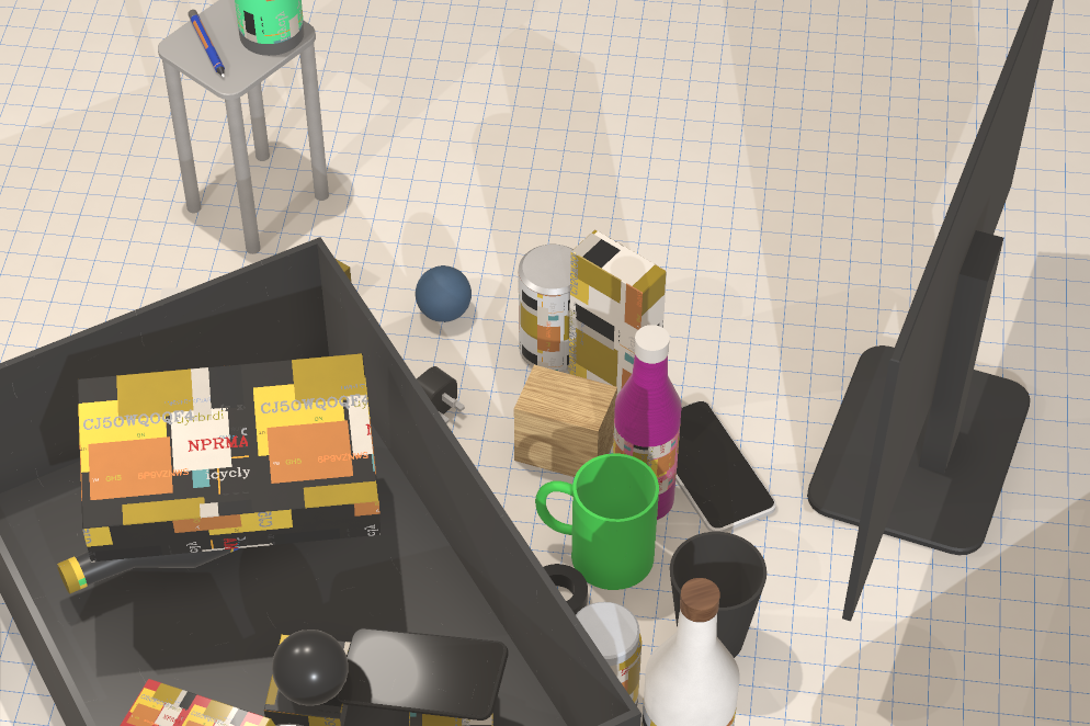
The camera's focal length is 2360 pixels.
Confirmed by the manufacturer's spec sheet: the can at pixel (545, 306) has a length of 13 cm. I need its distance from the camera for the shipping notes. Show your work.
Physical span ≈ 13.0 cm (as stated)
Opposite edges: (542, 367), (546, 244)
Span in pixels = √((546 - 542)² + (367 - 244)²) = 123 px
Distance from the camera = focal length · physical span / span in pixels = 2360 · 13.0 / 123 = 249.4 cm
